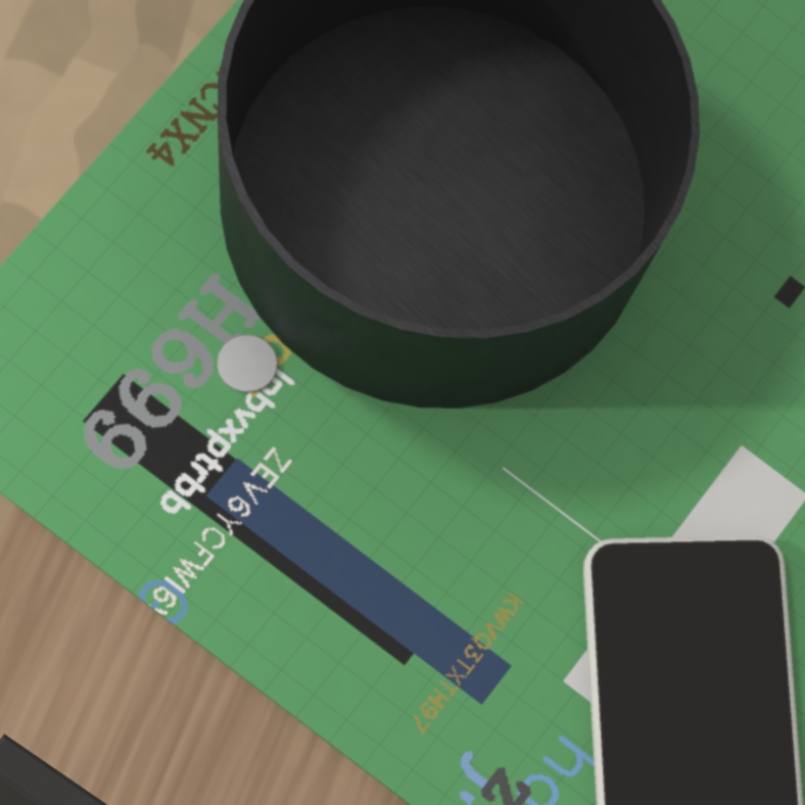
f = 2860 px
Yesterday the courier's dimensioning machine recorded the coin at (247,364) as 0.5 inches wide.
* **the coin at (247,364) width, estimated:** 0.5 inches
